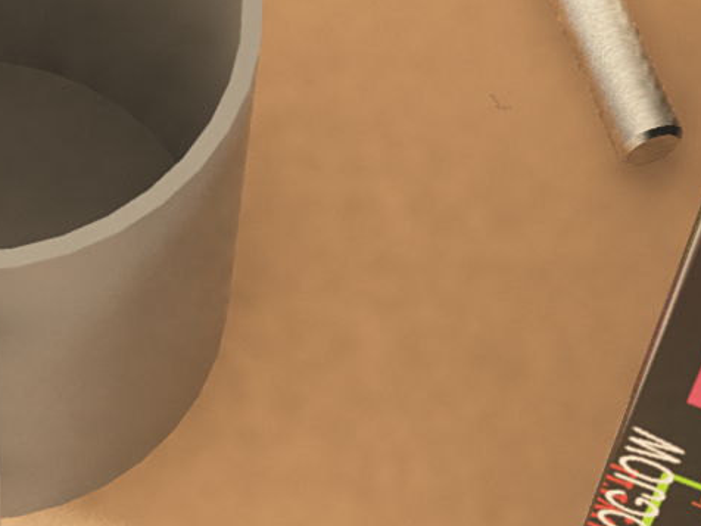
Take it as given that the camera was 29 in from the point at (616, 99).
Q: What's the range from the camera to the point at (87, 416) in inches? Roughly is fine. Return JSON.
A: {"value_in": 26}
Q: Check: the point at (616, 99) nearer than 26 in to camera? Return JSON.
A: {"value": false}
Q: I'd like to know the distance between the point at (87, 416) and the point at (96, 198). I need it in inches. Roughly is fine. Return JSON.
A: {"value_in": 3}
